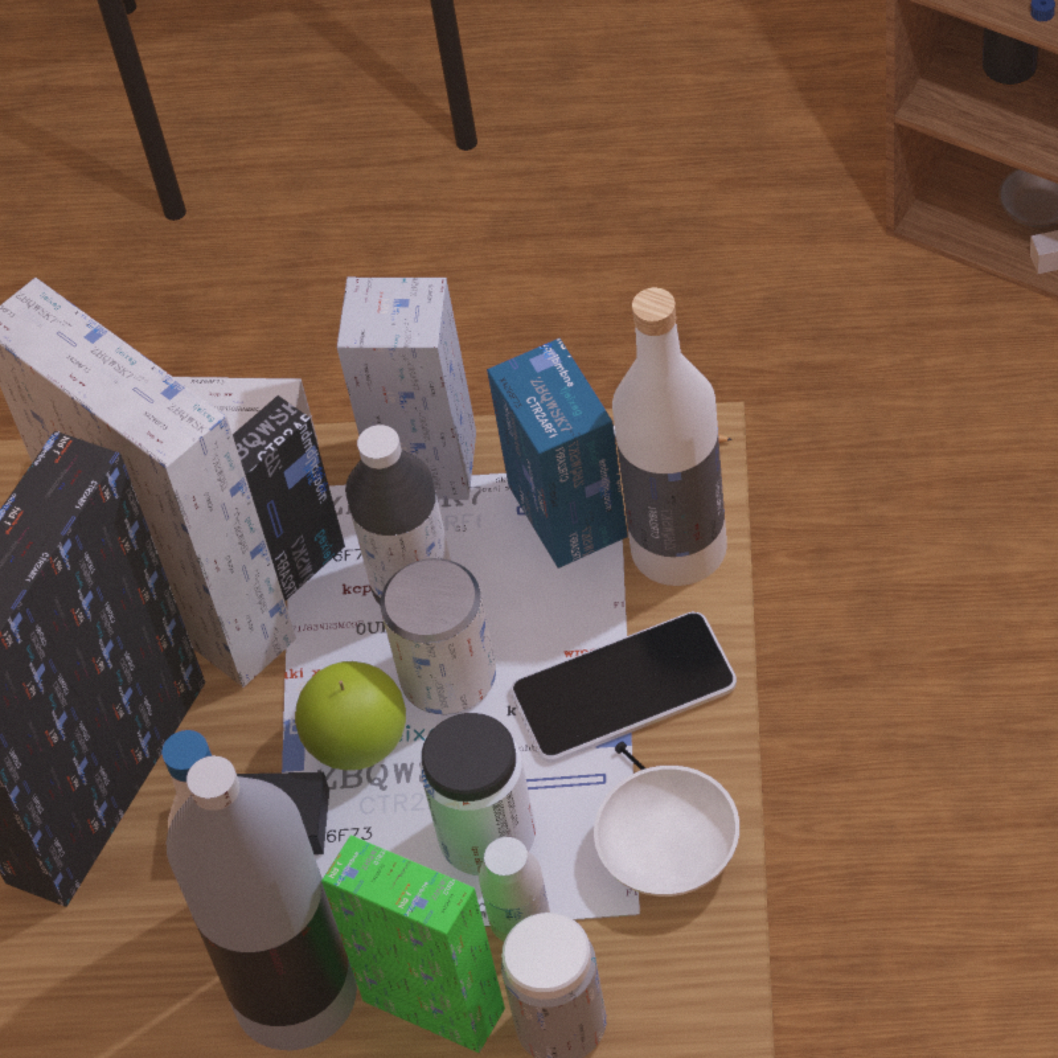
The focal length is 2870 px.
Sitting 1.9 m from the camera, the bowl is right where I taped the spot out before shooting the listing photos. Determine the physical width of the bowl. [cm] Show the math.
Depth = 190.0 cm (as stated)
Opposite edges: (594, 831), (738, 831)
Size in pixels = 738 - 594 = 144 px
Actual size = depth * size in pixels / focal length = 190.0 * 144 / 2870 = 9.5 cm
